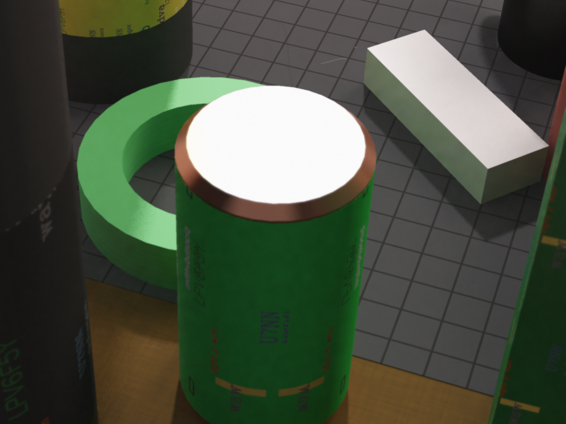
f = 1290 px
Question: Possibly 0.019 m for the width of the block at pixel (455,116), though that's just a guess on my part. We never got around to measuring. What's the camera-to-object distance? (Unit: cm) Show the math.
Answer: Physical size: about 4.0 cm
Edge pixels: (423, 144), (483, 85)
Size in pixels = sqrt((483 - 423)^2 + (144 - 85)^2) = 84 px
Depth = focal length * physical size / size in pixels = 1290 * 4.0 / 84 = 61.4 cm
